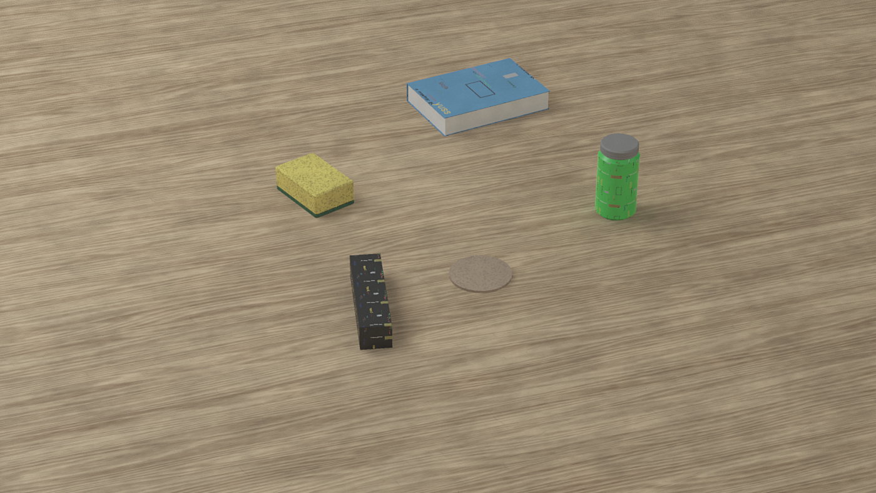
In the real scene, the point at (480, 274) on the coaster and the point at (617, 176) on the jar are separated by 0.26 metres, point to point.
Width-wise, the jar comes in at 0.06 metres.
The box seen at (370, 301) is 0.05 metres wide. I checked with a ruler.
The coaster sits 2.61 metres from the camera.
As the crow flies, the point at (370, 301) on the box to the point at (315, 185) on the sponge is 0.33 metres.
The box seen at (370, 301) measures 0.05 metres across.
